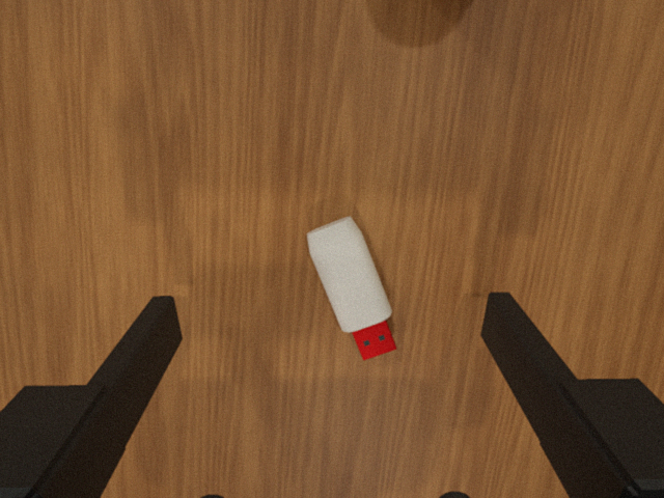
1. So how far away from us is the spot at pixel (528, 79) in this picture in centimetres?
11.8
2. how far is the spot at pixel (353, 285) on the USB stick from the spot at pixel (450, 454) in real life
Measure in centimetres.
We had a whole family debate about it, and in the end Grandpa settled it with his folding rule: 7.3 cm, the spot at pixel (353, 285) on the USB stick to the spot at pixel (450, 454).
7.3
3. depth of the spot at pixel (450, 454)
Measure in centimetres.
13.6
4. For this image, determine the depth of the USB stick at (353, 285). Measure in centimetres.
11.5
